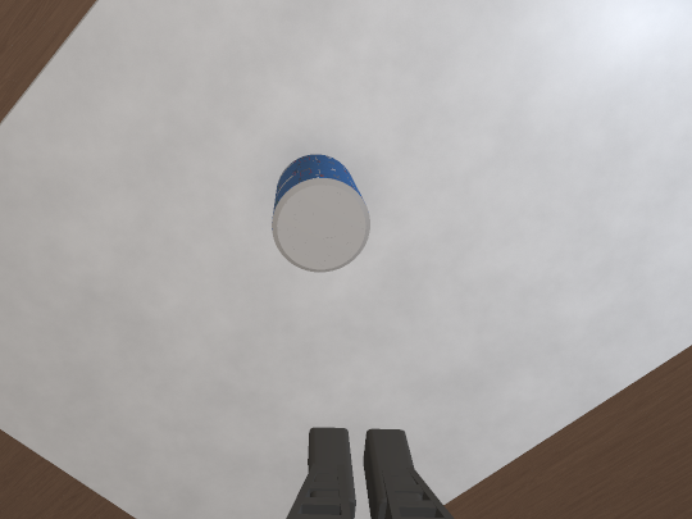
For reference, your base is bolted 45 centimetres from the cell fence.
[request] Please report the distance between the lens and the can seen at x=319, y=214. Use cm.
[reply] Approximately 36.2 cm
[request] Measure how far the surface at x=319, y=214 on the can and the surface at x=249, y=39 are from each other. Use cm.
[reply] Approximately 17.3 cm
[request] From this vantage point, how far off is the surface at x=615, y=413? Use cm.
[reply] Approximately 173 cm
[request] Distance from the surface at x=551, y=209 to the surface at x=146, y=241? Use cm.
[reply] Approximately 39.5 cm
